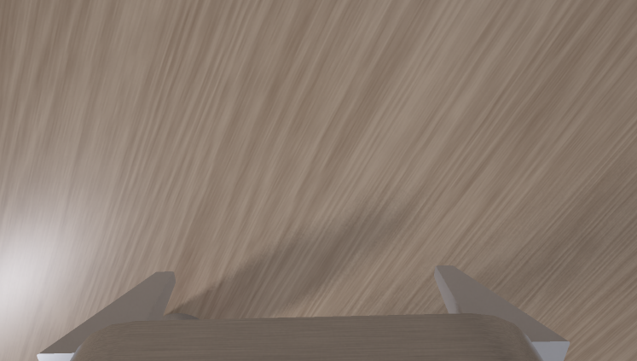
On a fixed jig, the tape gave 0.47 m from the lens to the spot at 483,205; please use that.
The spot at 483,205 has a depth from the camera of 0.47 m.
